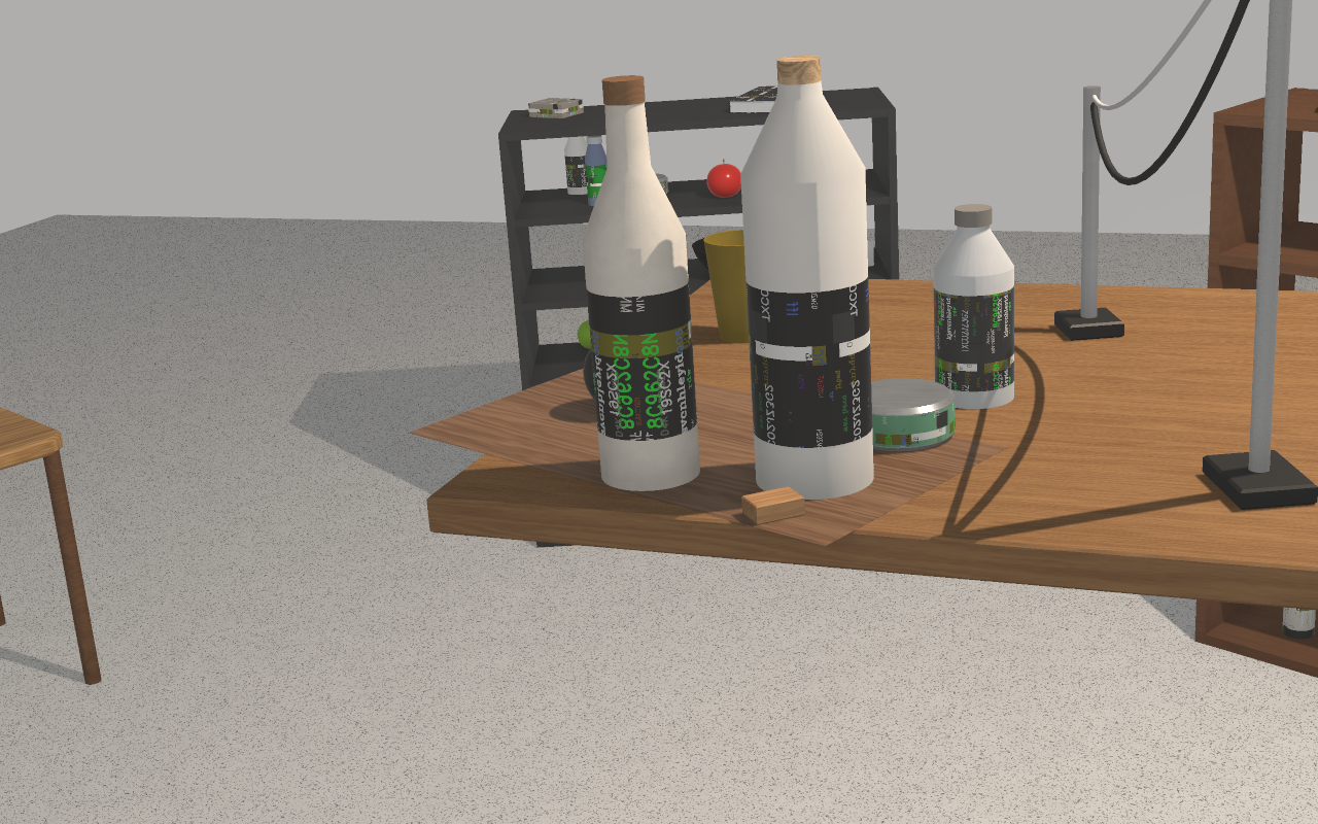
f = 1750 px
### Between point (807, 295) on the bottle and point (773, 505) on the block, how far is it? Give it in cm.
15 centimetres

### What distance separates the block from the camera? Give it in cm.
123 centimetres

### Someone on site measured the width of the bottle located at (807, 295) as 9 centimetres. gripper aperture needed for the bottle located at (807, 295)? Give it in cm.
9 centimetres

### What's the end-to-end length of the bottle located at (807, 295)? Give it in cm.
33 centimetres

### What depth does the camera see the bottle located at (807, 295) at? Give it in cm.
128 centimetres

